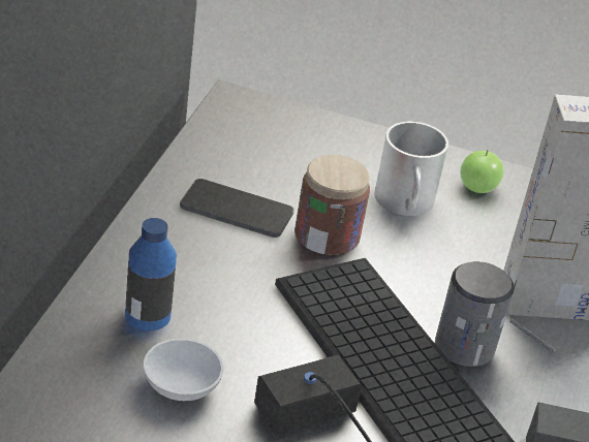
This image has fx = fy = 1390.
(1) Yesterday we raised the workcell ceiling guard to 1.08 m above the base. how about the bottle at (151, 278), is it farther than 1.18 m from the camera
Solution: yep
